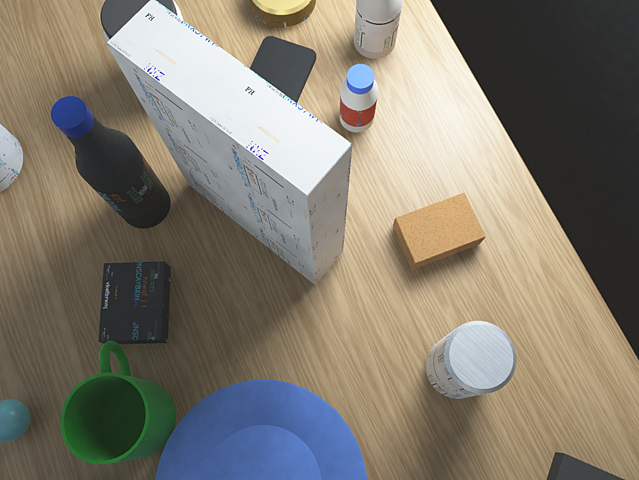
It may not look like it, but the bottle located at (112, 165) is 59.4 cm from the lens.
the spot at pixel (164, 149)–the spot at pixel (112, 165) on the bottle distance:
18.2 cm
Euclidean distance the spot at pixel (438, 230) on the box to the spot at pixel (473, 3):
72.6 cm
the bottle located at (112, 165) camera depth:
59.4 cm
